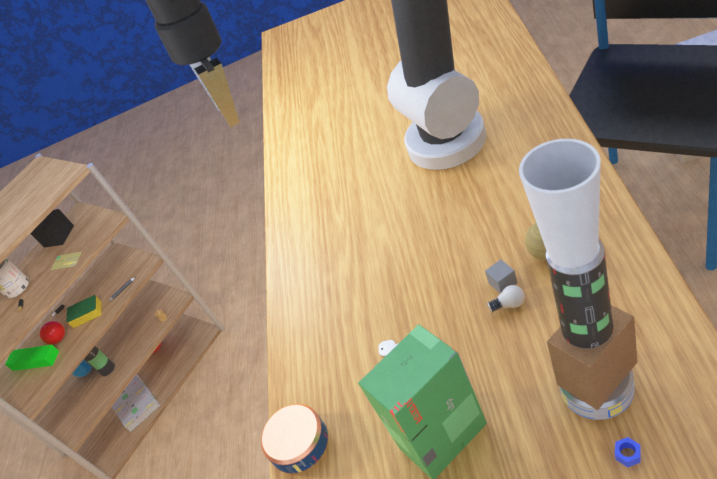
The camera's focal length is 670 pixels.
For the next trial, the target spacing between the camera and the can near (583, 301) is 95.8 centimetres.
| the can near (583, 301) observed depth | 64.7 centimetres |
